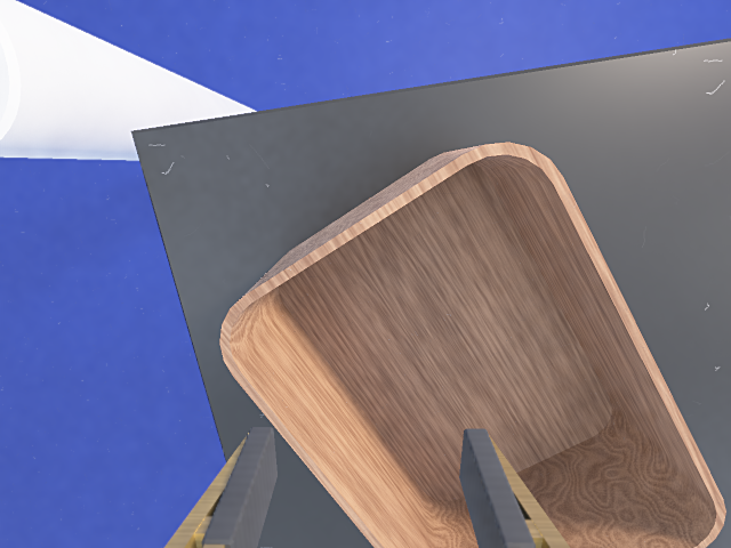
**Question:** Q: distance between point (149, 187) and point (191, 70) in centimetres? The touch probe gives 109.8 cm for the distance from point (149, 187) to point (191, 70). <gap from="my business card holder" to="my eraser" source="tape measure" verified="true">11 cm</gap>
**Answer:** 109.8 cm

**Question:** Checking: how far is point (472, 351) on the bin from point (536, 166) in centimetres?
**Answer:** 18.9 cm

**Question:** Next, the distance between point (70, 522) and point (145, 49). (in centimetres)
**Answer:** 198.5 cm

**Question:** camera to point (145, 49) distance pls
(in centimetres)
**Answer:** 115.9 cm

